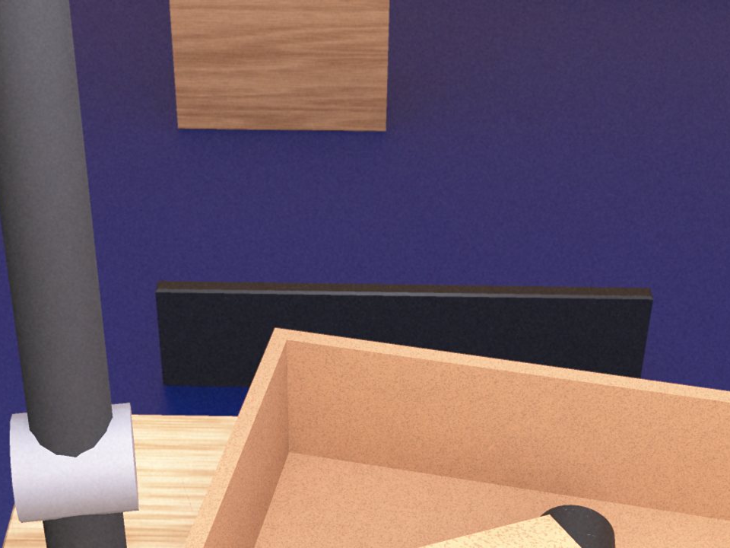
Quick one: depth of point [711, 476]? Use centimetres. 112
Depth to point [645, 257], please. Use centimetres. 287.2
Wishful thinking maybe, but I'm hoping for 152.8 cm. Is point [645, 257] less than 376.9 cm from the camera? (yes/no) Yes.
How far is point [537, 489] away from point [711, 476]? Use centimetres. 13.5
